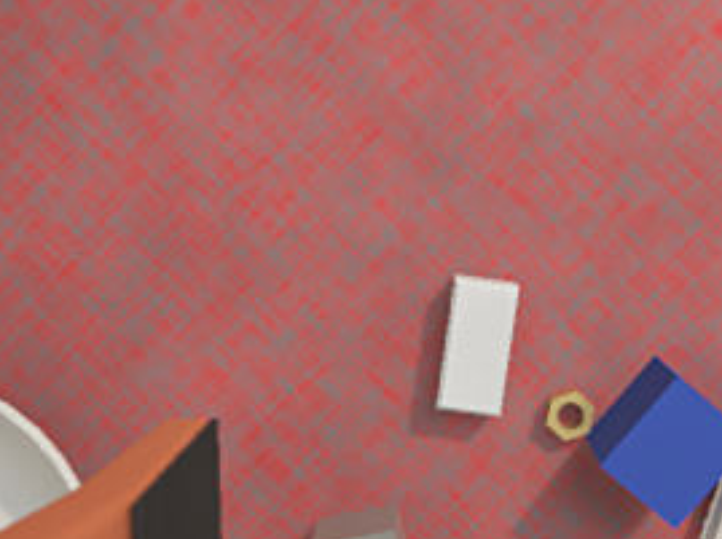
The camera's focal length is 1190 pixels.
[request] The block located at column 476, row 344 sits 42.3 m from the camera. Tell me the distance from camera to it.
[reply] Roughly 42.3 centimetres. The 42.3 m figure must have the wrong number or unit.
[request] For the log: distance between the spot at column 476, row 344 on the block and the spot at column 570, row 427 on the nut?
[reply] 5 centimetres
